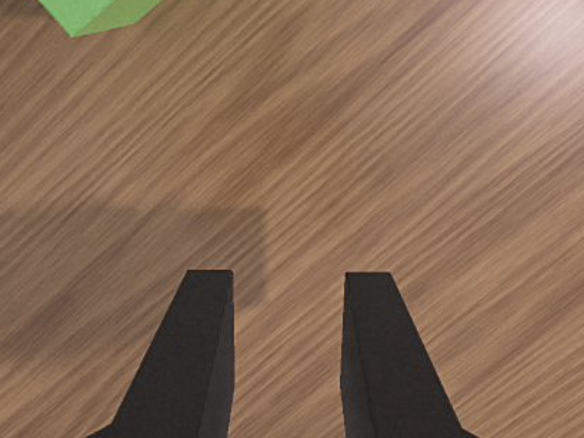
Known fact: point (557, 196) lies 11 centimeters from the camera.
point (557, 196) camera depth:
11 centimeters
